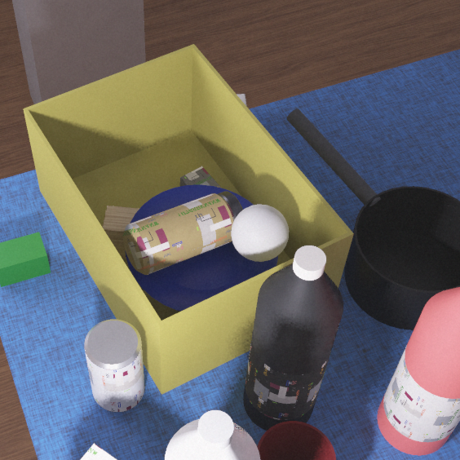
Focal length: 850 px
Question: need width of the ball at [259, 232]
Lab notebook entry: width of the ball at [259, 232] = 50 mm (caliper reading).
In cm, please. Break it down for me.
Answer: True span = 5.0 cm (from the question)
There's nothing to calculate: the width is 5.0 cm.
